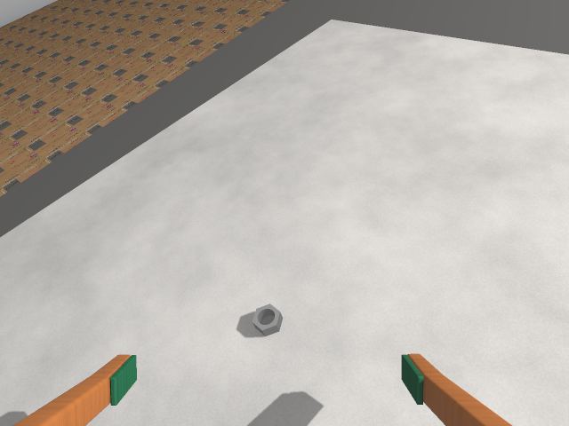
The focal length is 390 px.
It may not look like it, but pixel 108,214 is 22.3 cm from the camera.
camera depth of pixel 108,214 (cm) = 22.3
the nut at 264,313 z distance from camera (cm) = 15.5
